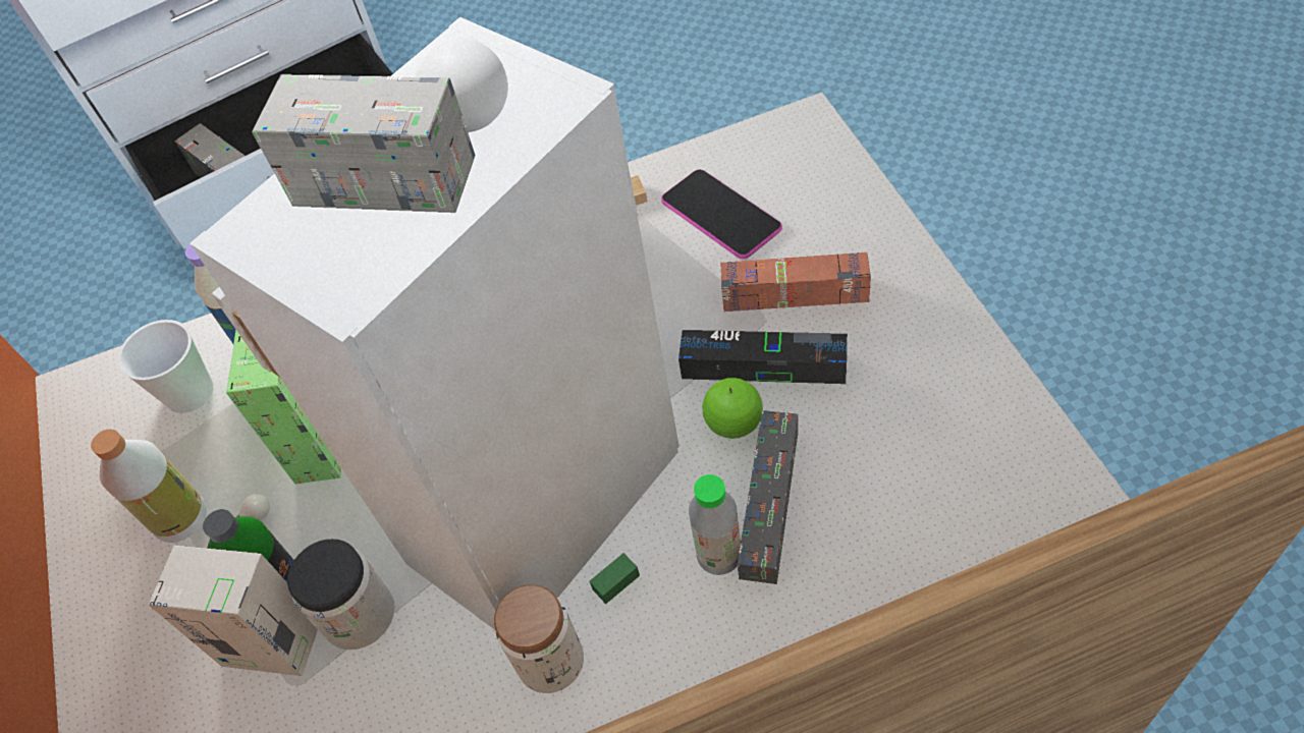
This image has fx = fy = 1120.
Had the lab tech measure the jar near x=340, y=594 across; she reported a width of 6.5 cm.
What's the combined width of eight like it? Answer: 52 cm
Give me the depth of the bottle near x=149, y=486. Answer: 99.9 cm
